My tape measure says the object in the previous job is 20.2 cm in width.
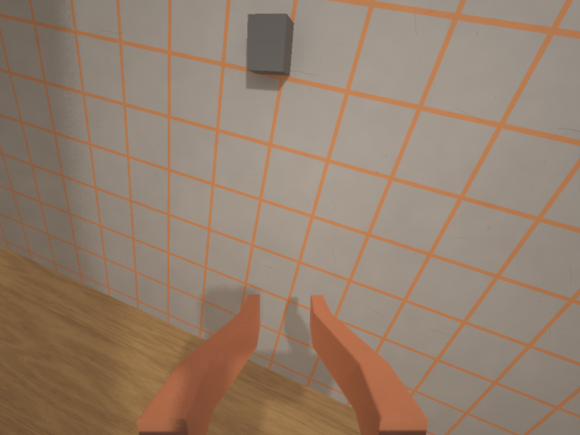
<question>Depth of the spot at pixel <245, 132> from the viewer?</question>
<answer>Approx. 20.7 cm</answer>
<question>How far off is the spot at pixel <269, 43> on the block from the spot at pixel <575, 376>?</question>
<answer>Approx. 35 cm</answer>
